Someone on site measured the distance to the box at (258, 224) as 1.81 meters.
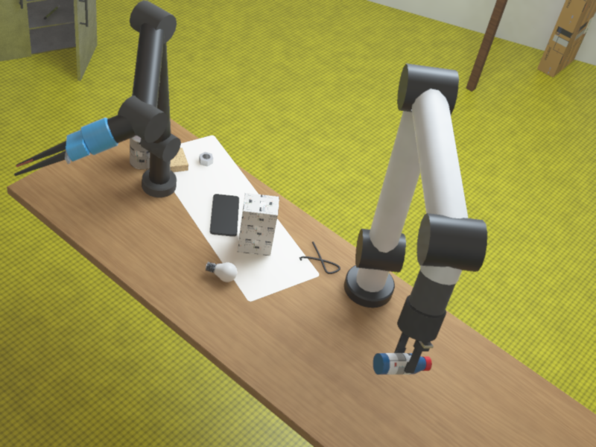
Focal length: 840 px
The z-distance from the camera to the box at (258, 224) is 1.81 meters.
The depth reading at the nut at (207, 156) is 2.07 meters.
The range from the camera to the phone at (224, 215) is 1.94 meters.
